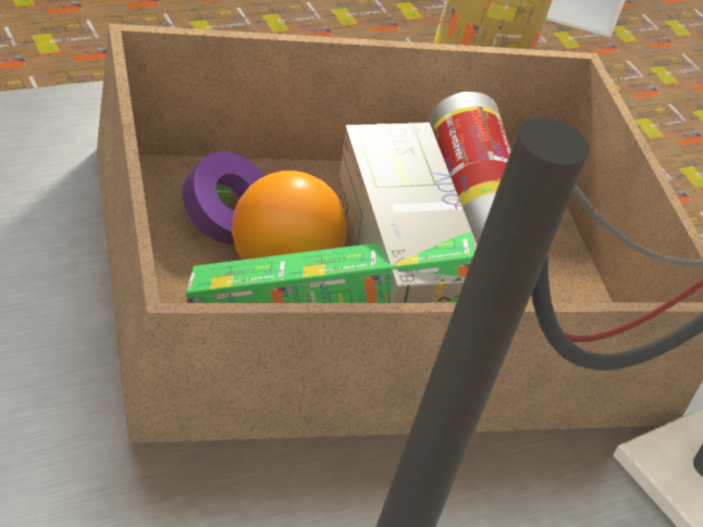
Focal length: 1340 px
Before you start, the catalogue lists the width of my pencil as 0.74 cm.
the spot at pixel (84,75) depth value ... 249 cm
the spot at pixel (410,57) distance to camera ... 106 cm
